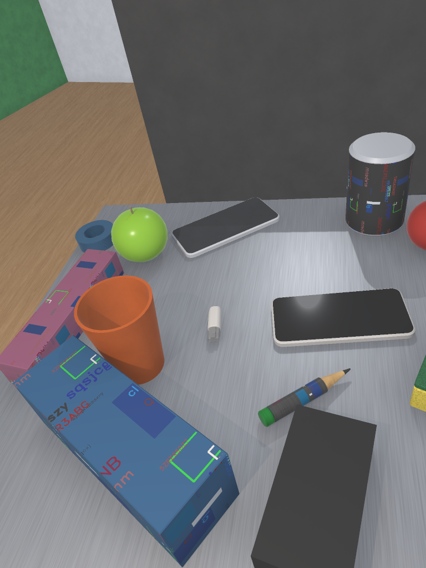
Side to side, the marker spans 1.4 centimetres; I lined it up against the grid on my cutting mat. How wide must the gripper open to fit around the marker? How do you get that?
True size = 1.4 cm (your figure)
Answer: 1.4 cm
